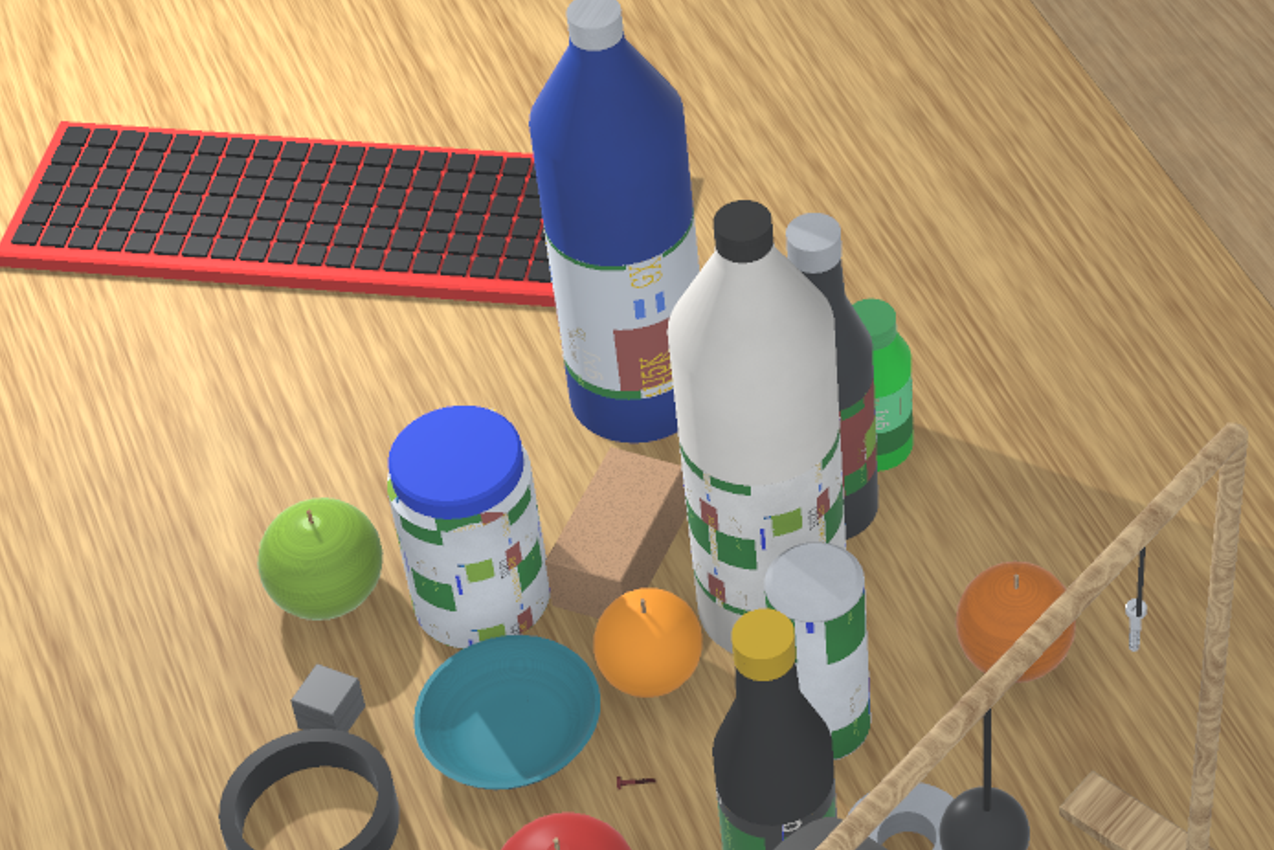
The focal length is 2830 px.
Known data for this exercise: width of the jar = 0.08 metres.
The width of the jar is 0.08 metres.
